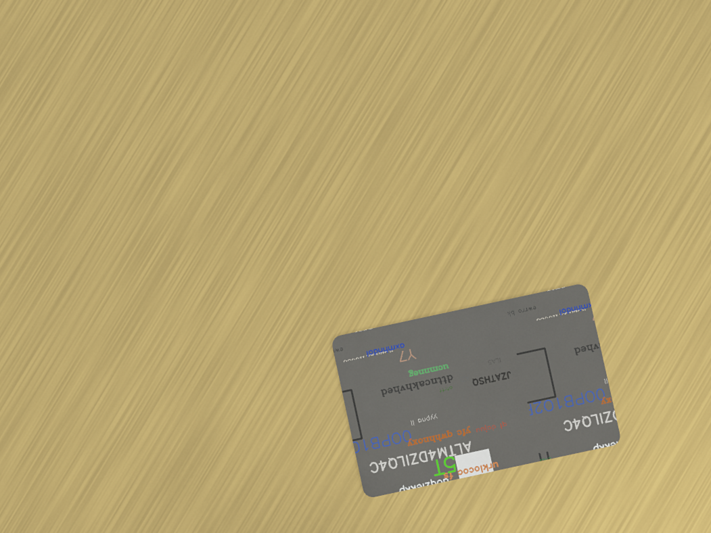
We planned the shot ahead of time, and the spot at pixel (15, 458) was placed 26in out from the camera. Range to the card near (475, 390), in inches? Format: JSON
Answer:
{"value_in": 26}
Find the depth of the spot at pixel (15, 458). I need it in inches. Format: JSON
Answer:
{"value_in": 26}
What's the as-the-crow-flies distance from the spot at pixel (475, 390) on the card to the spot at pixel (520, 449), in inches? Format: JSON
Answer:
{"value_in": 0.9}
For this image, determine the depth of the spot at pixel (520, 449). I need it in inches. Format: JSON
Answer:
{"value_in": 26}
